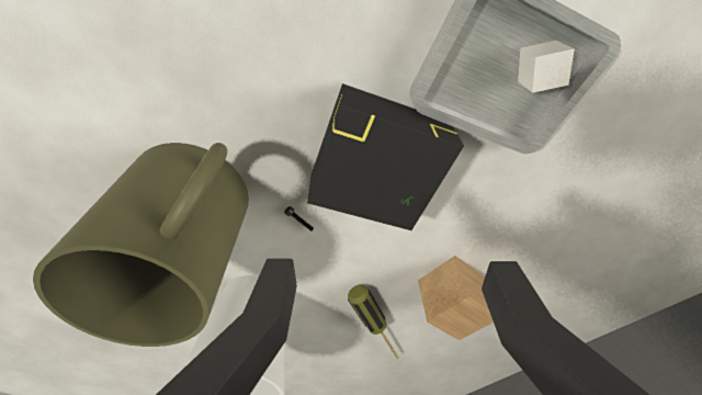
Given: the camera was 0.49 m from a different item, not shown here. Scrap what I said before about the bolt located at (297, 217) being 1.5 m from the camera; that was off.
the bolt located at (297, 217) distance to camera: 0.27 m
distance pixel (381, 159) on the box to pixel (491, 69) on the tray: 0.086 m
